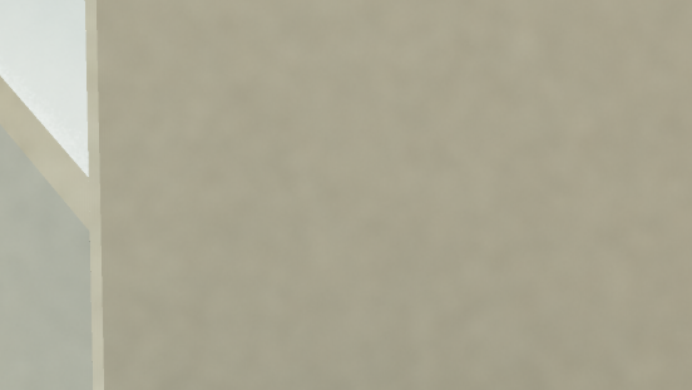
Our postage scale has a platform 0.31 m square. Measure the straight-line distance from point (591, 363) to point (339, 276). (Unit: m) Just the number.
0.07
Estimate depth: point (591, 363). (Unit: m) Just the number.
1.37
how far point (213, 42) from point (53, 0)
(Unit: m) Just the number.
0.23
